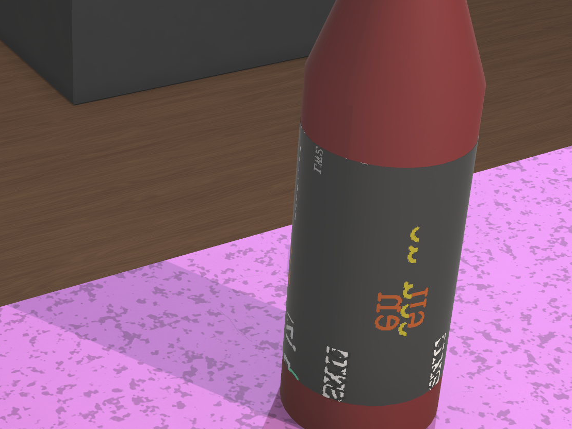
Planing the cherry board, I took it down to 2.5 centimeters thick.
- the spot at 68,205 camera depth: 201.7 centimeters.
